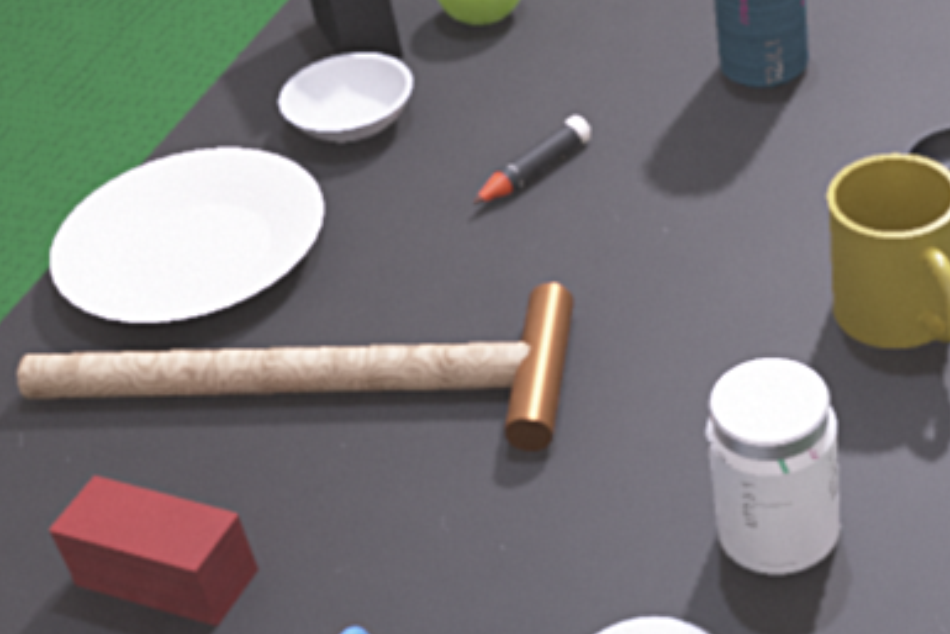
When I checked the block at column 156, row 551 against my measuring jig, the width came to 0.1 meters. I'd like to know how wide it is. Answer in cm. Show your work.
Real span = 10.0 cm (given)
So the width is 10.0 cm.
